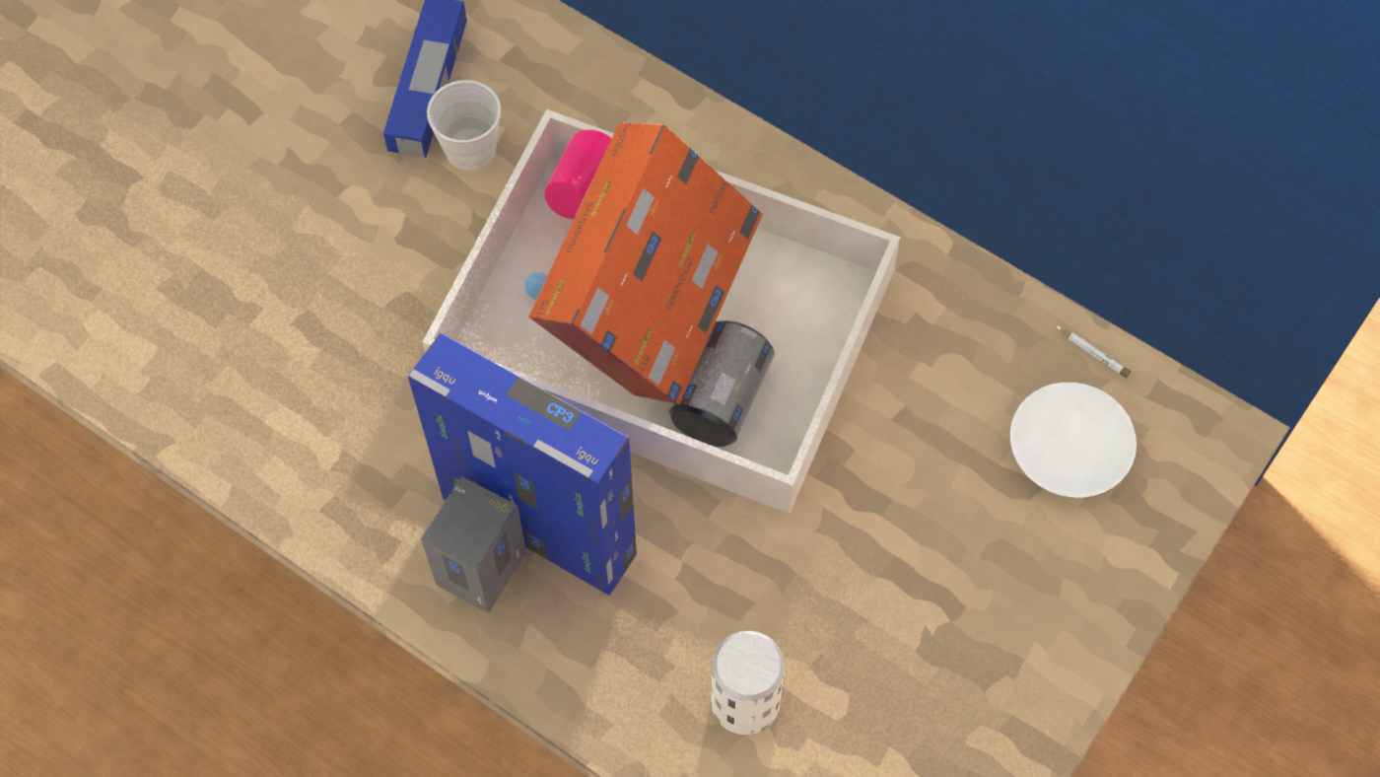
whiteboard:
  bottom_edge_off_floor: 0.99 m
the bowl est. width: 0.13 m
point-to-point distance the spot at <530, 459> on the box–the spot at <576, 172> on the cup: 0.42 m
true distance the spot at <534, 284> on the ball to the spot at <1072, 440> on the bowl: 0.58 m
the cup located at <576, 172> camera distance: 2.12 m
